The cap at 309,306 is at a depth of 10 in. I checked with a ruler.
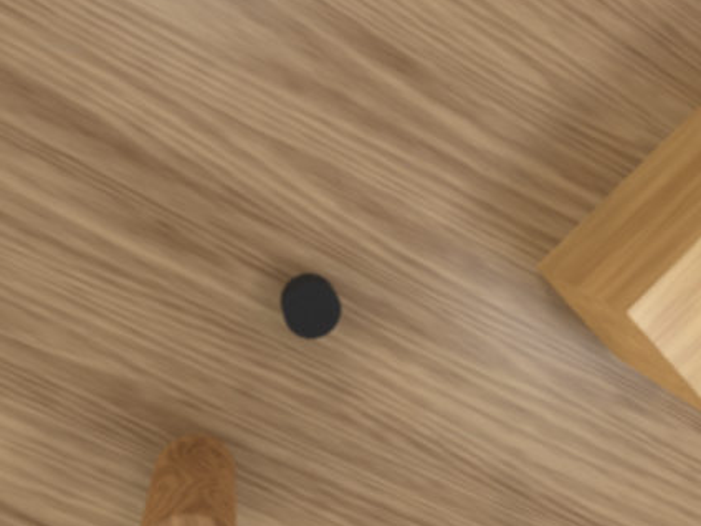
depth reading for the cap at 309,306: 10 in
